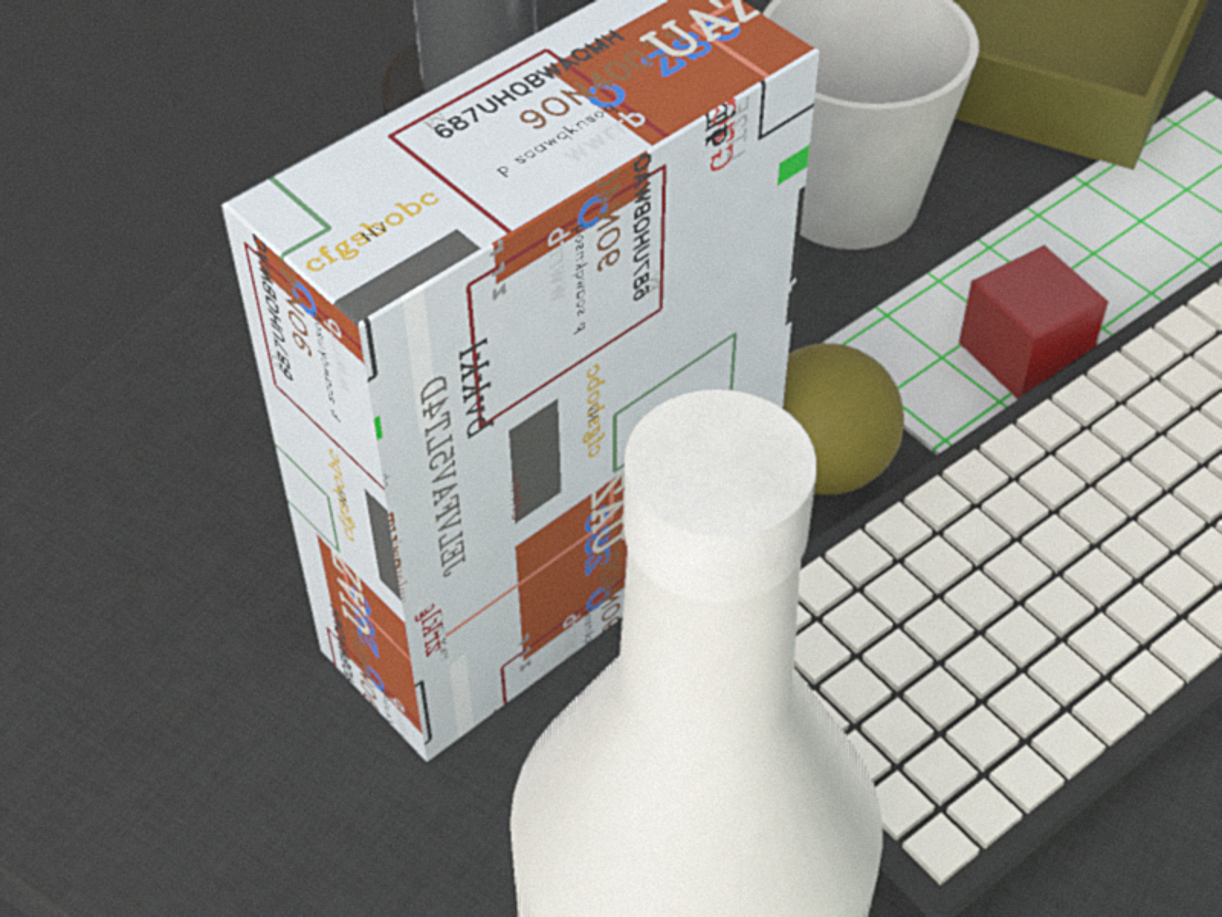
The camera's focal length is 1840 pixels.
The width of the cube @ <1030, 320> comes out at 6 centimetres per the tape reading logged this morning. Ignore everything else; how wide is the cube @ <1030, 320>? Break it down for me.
True size = 6.0 cm (as stated)
There's nothing to calculate: the width is 6.0 cm.
